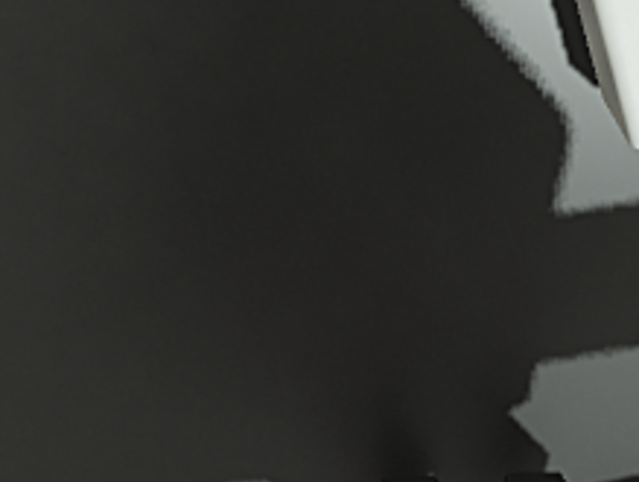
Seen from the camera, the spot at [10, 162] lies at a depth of 126 mm.
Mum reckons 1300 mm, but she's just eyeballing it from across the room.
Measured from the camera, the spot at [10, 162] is 126 mm away.
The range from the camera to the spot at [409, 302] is 143 mm.
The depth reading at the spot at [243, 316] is 141 mm.
